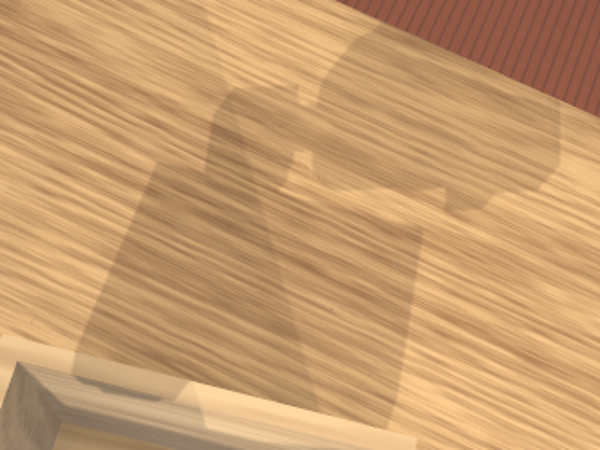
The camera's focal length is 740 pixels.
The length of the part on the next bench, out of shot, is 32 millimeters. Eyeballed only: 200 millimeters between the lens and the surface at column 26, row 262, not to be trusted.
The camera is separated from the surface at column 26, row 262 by 277 millimeters.
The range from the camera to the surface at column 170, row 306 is 280 millimeters.
